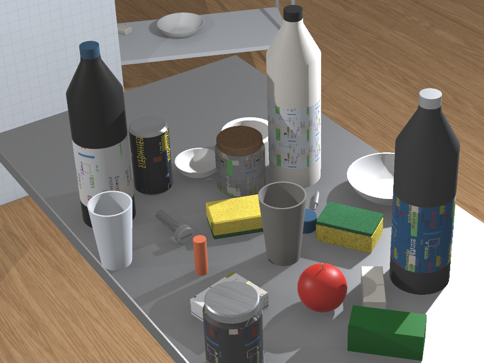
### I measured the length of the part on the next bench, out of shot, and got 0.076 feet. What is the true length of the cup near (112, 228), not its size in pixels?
0.4 feet

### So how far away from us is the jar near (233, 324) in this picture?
4.7 feet

